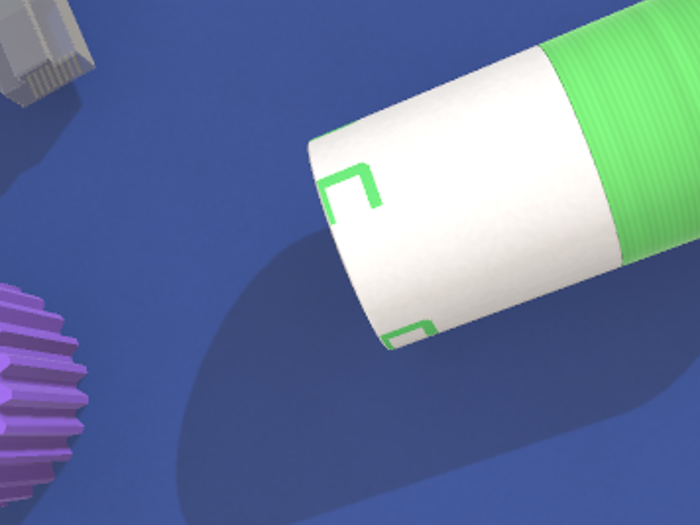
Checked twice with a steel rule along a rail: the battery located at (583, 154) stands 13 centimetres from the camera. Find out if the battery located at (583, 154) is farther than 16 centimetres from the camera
no
